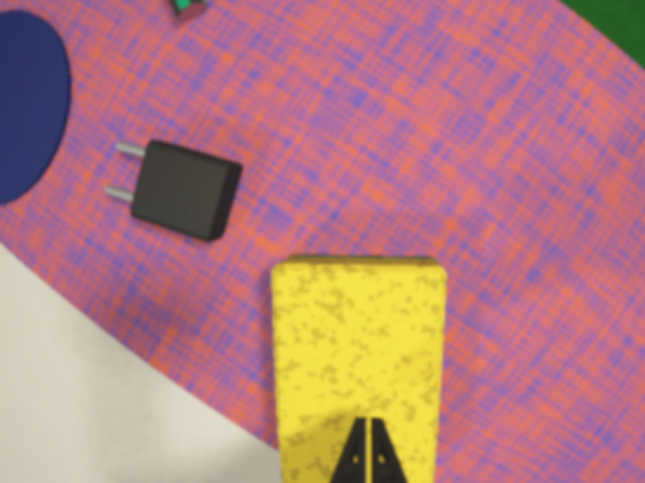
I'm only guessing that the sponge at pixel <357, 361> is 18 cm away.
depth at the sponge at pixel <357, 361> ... 17.7 cm.
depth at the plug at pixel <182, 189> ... 18.6 cm.
